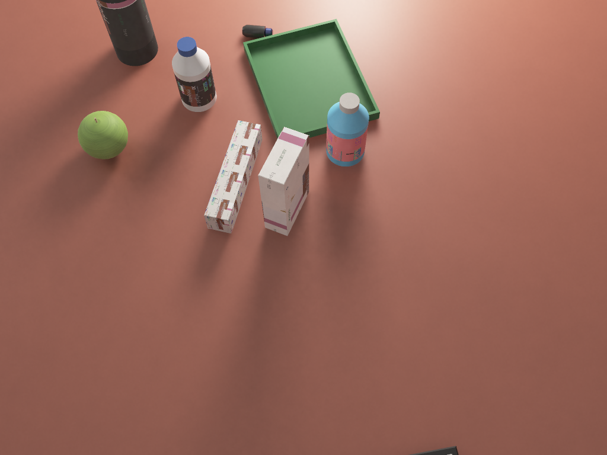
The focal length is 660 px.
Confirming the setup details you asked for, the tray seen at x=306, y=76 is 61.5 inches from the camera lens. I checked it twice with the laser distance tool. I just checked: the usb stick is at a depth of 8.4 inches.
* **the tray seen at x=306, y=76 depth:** 61.5 inches
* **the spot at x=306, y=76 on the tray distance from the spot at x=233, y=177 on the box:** 13.7 inches
